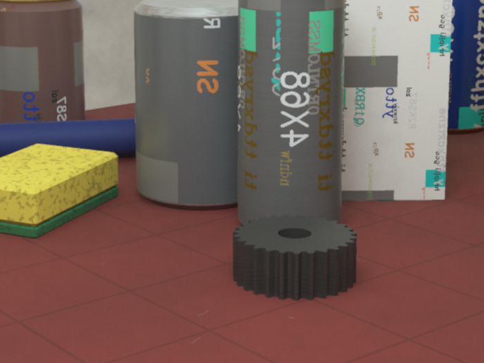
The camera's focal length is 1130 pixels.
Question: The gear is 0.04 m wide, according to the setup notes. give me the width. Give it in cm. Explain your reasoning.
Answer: Actual size ~ 4.0 cm (from the question)
So the width is 4.0 cm.
